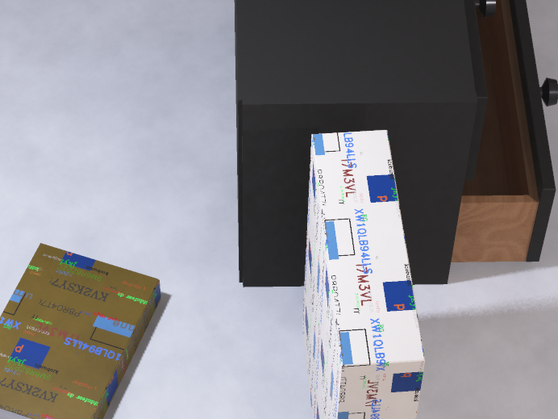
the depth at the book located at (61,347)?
4.9 feet.
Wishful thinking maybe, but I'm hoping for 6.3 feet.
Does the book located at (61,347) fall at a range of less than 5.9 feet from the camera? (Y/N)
Y.
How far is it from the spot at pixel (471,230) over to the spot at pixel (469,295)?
0.2 feet.
